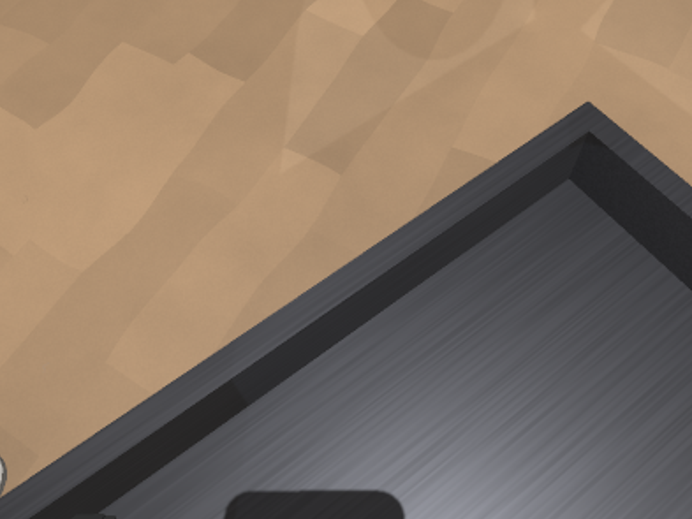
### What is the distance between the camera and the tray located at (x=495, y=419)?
The distance between the lens and the tray located at (x=495, y=419) is 17.6 cm.

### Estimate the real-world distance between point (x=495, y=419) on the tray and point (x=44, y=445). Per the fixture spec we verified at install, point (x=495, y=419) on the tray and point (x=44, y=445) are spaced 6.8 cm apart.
Point (x=495, y=419) on the tray and point (x=44, y=445) are 6.8 cm apart.

